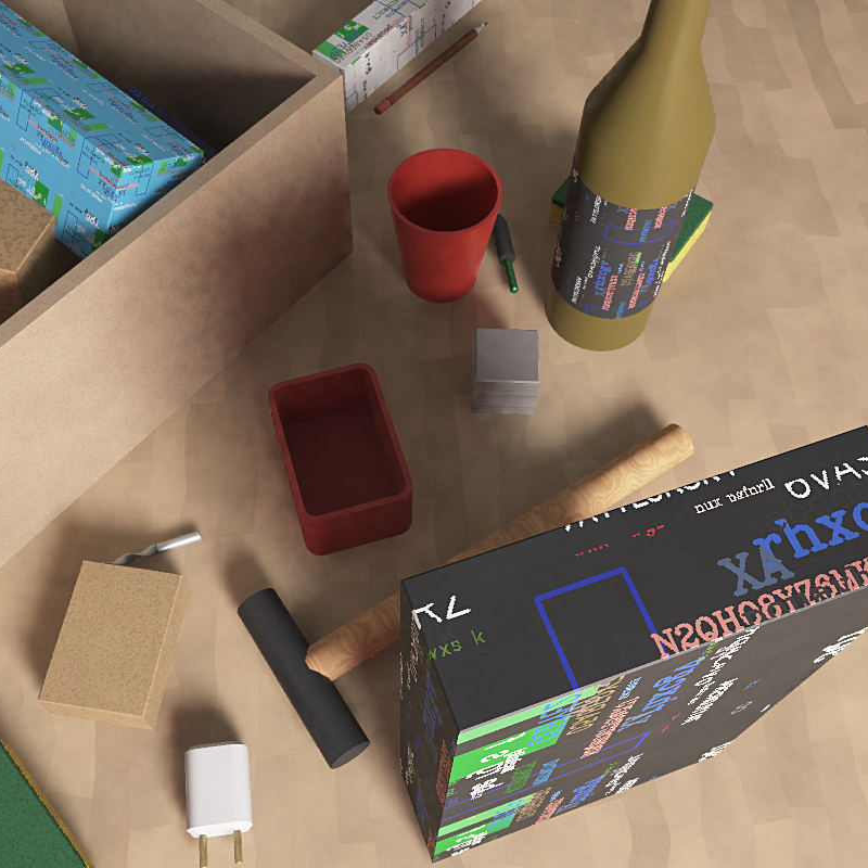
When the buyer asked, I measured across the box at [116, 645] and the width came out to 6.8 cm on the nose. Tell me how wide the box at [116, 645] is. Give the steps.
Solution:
Real span ≈ 6.8 cm (from the question)
No estimate is needed, so the answer is 6.8 cm.
